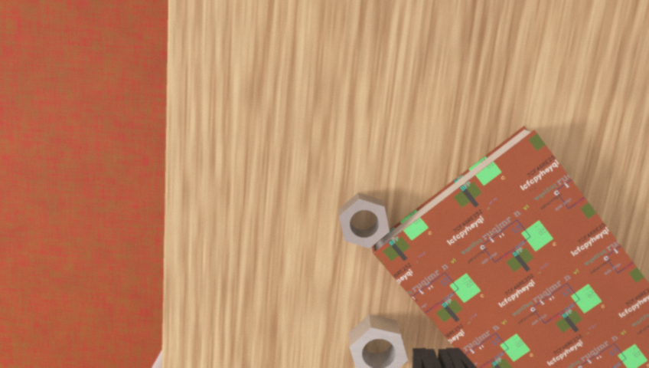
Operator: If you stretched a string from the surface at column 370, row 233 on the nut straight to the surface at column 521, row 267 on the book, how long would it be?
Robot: 108 millimeters
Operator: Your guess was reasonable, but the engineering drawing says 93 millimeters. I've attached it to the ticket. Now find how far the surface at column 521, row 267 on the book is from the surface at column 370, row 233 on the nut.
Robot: 93 millimeters
